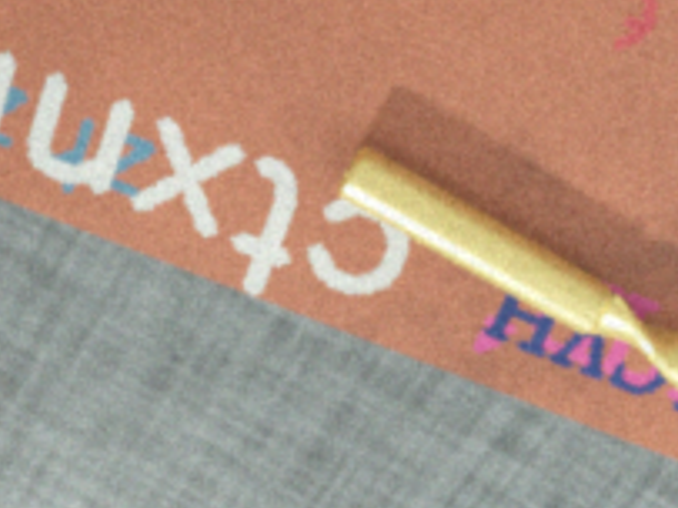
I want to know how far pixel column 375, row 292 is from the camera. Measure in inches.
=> 9 inches
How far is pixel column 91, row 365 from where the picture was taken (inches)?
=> 9.6 inches
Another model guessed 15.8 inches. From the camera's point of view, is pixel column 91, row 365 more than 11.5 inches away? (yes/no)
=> no
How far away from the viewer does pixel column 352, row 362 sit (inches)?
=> 9.3 inches
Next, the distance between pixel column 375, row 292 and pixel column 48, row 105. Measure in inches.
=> 2.4 inches
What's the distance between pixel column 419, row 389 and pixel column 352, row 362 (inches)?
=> 0.5 inches
